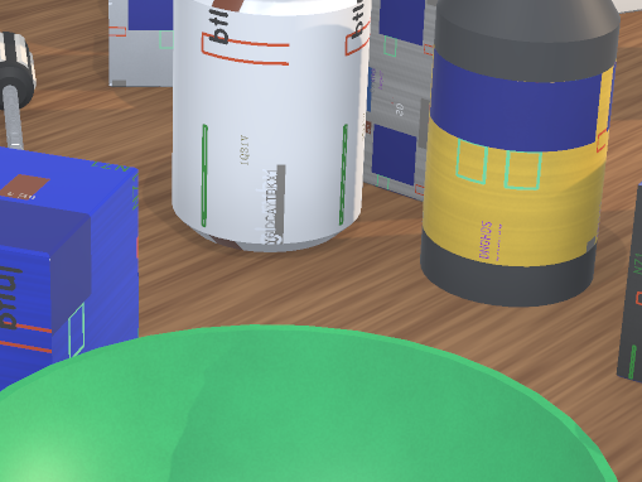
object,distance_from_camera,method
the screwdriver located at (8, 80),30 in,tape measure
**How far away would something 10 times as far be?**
300 in

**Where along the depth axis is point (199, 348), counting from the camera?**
about 20.4 in

